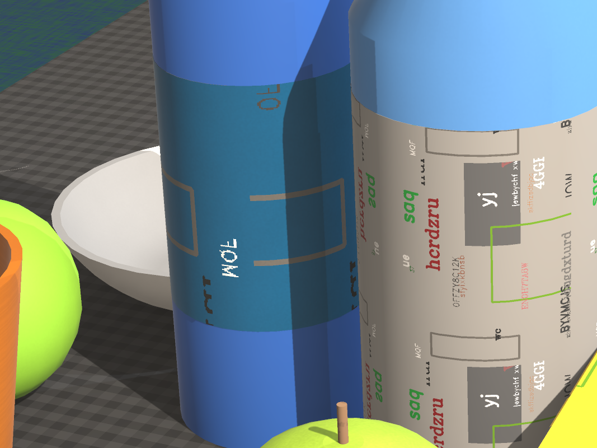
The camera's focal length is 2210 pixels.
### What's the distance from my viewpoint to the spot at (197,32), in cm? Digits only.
59.9

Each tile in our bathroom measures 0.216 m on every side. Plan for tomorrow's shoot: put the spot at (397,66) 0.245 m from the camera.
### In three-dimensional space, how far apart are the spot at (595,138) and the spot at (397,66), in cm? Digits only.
5.6

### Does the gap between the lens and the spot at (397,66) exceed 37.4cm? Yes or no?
yes

